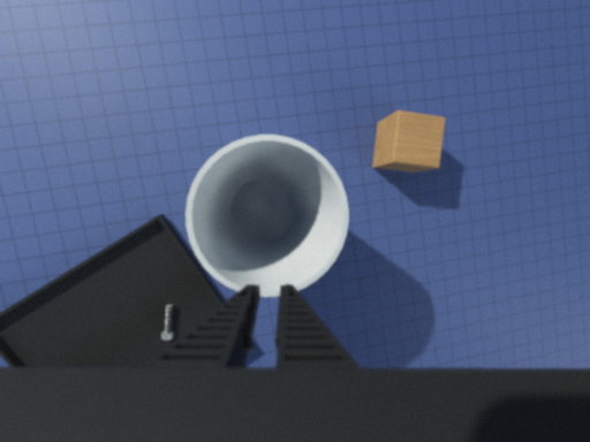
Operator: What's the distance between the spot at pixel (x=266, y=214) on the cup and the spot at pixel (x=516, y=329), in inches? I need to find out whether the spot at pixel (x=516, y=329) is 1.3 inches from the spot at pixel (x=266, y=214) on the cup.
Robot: 11.4
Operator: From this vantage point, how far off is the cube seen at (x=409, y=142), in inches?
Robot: 9.4
